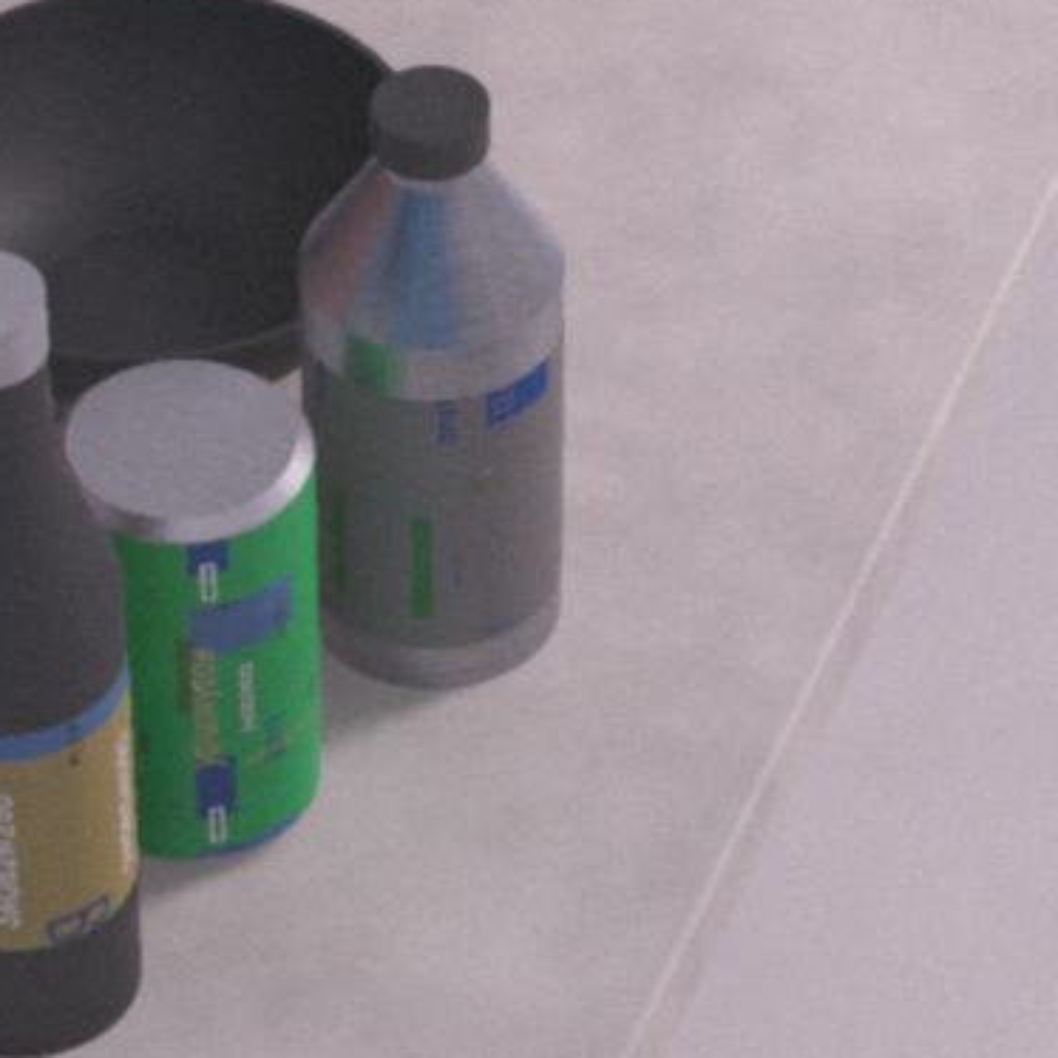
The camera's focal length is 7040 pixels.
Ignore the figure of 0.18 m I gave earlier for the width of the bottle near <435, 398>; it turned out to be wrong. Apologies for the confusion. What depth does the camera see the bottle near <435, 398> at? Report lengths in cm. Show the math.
Actual span ≈ 6.7 cm
Edges: (302, 377), (563, 377)
Span in the image = 563 − 302 = 261 px
Depth = focal length × actual span / span in the image = 7040 × 6.7 / 261 = 180.7 cm
